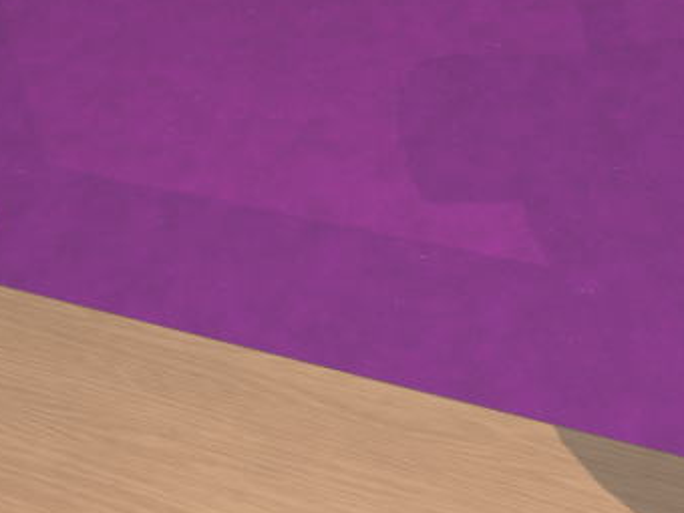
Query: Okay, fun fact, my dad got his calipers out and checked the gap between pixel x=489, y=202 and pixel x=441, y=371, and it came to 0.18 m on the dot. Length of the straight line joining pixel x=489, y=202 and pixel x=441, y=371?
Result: 0.18 m
